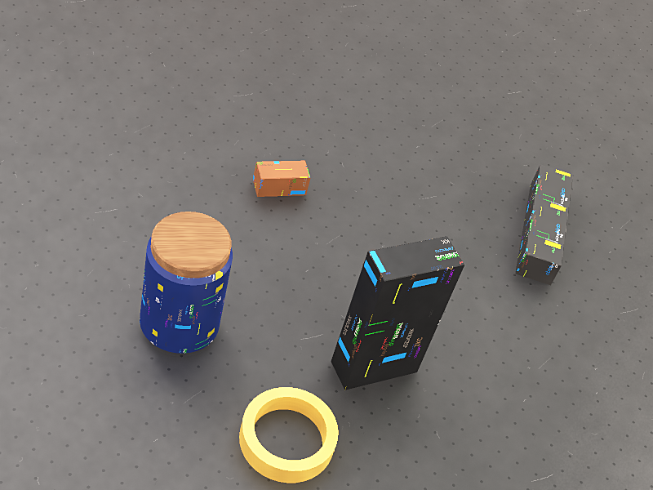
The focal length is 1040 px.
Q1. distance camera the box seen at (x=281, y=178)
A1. 130.9 centimetres

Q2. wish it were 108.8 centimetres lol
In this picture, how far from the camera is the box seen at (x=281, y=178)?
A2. 130.9 centimetres

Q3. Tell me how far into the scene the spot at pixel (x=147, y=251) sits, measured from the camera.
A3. 106.8 centimetres

